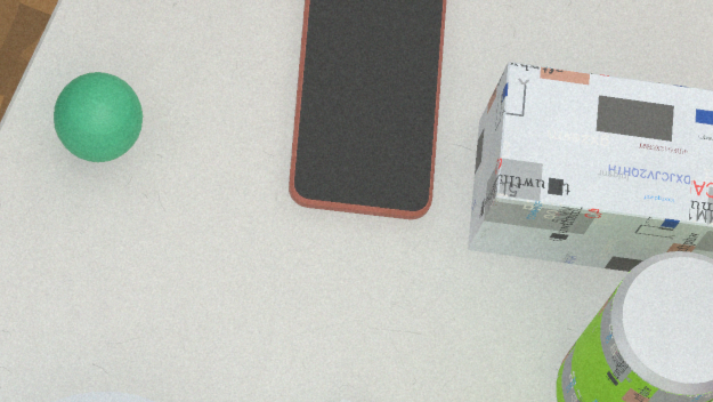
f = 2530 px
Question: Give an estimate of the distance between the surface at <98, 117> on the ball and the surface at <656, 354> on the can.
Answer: 28.8 centimetres.

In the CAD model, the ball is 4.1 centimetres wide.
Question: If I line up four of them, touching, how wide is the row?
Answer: 16.4 centimetres.

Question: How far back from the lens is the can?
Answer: 109.1 centimetres.

